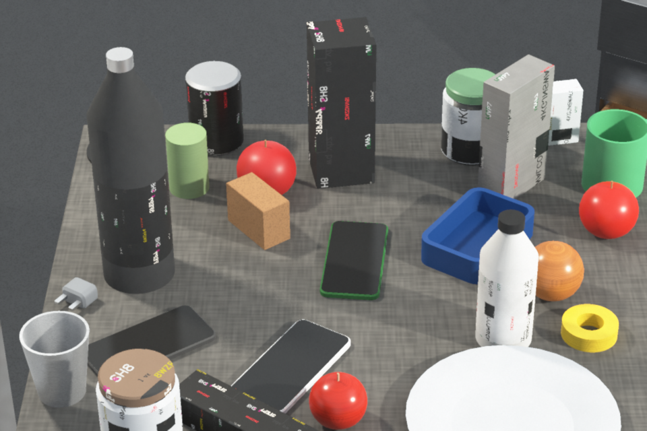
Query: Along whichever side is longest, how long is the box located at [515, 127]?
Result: Around 0.18m long.
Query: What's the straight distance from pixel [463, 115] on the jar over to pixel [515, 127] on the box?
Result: It's about 0.11m.
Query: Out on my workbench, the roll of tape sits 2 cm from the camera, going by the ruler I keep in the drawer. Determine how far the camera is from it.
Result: I think there's been a mix-up: it looks like 1.96m, not 2 cm.
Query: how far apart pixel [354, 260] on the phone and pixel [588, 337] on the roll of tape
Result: It's about 0.31m.
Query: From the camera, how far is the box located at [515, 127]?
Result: Looks like 2.14m.
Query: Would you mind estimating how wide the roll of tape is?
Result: Something like 0.06m.
